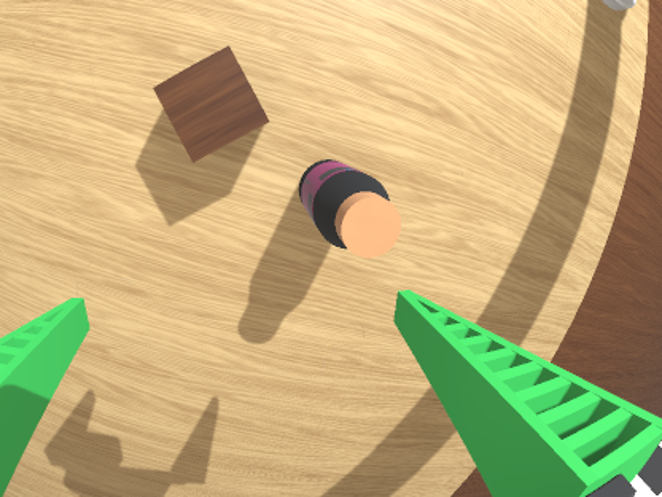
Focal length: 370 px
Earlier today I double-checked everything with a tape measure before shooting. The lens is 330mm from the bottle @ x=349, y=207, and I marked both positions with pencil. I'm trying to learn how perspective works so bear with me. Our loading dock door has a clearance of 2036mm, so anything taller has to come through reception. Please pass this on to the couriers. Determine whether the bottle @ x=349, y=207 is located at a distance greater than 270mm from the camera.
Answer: yes
